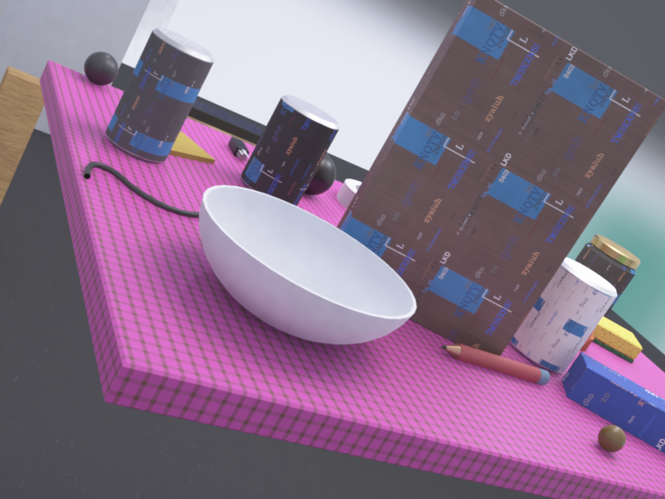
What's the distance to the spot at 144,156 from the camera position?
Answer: Around 84 cm.
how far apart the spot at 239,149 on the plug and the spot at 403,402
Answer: Around 49.6 cm.
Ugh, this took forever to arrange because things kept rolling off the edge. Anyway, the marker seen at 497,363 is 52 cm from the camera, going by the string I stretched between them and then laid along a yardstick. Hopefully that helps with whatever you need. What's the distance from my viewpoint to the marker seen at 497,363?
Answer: 52 cm.
